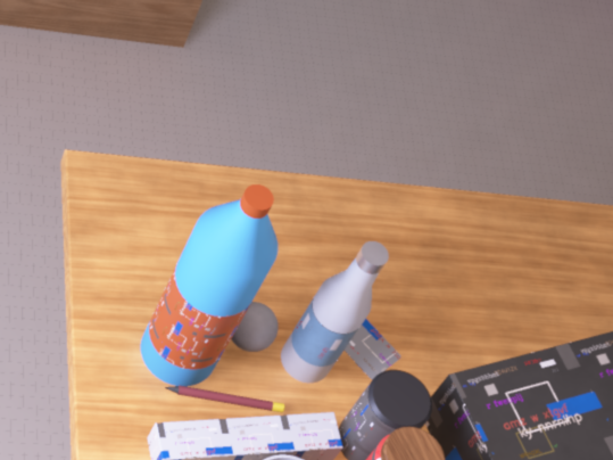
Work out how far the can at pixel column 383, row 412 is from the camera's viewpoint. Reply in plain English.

1.78 meters, roughly.

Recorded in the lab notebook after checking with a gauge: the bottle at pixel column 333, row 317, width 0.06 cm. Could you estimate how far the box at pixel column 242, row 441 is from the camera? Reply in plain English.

The camera is 1.79 meters from the box at pixel column 242, row 441.

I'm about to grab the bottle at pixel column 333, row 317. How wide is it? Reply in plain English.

That 0.06 cm doesn't fit this picture. I'd estimate 0.06 meters.

